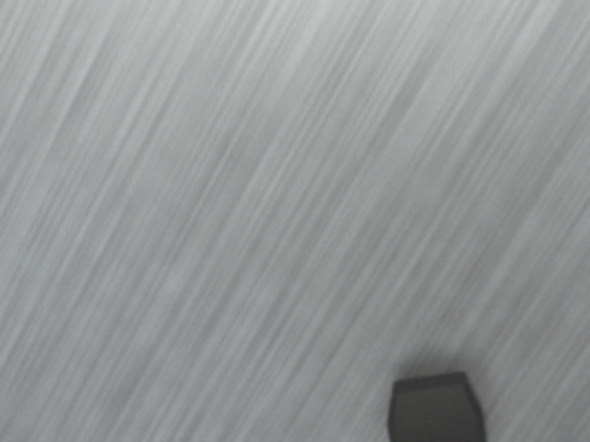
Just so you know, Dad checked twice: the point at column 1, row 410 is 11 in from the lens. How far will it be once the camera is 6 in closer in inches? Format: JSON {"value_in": 5}
